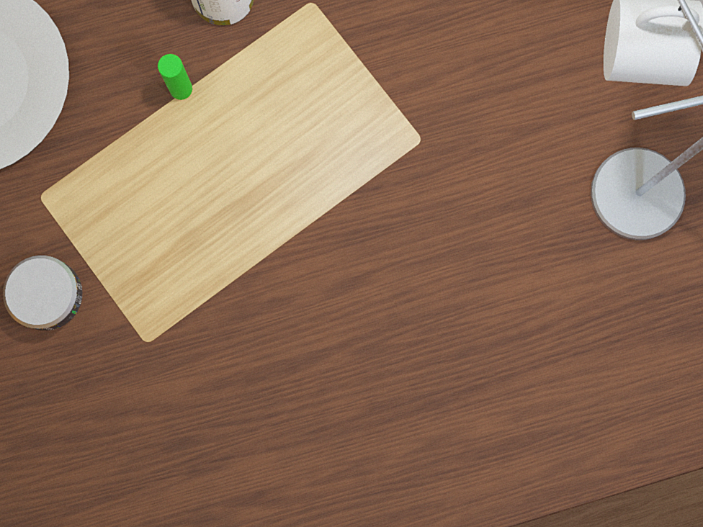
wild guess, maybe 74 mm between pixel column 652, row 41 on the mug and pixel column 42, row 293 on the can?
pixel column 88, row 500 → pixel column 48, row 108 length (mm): 466
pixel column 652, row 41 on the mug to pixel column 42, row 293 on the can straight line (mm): 713
